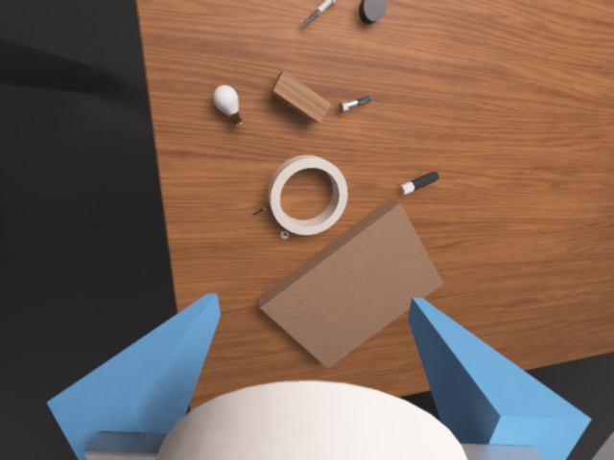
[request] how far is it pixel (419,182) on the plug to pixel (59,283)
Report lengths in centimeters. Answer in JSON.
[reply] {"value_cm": 138.5}
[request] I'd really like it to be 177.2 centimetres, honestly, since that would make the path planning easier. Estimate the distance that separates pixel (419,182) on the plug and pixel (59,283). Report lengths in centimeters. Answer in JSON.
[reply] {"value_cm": 138.5}
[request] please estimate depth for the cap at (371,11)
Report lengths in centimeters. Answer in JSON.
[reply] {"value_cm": 28.7}
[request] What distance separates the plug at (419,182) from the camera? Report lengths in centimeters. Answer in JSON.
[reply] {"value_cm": 38.3}
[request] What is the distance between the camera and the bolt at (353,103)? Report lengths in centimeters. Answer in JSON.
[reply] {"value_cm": 32.2}
